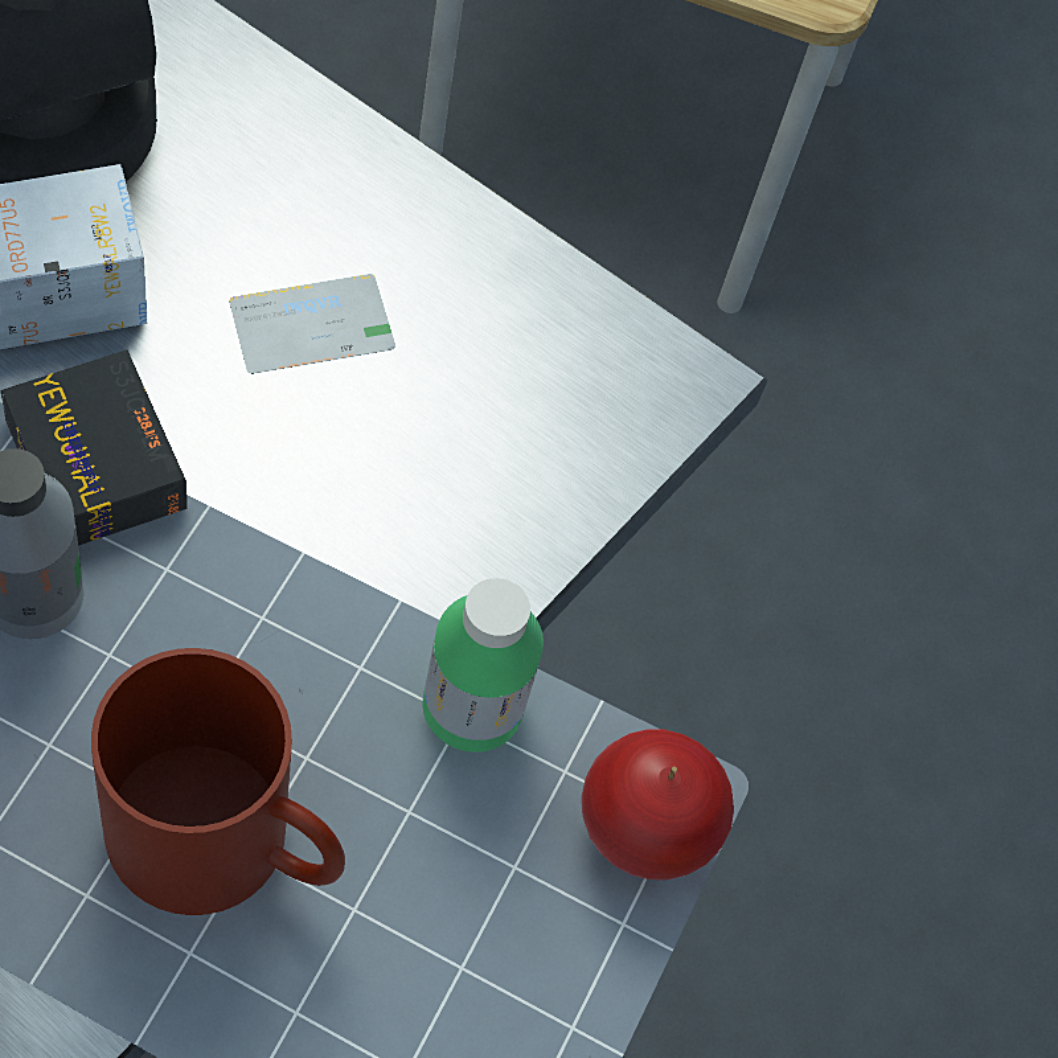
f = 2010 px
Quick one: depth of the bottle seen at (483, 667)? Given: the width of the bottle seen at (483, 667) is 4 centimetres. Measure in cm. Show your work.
True size = 4.0 cm (as stated)
Opposite edges: (433, 650), (533, 679)
Size in the image = √((533 − 433)² + (679 − 650)²) = 104 px
Depth = focal length × true size ÷ size in the image = 2010 × 4.0 ÷ 104 = 77.3 cm
